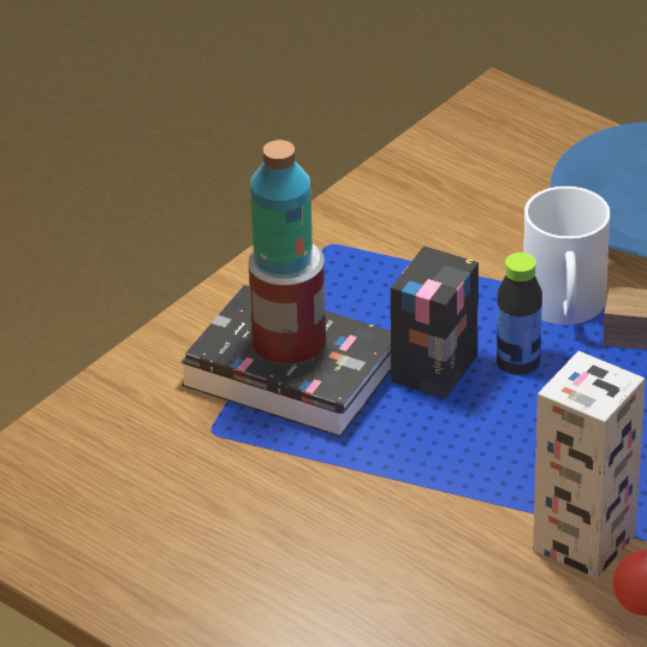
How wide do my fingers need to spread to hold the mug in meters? around 0.08 m
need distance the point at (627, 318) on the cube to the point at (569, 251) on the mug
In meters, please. around 0.09 m
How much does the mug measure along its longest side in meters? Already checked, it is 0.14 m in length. 0.14 m
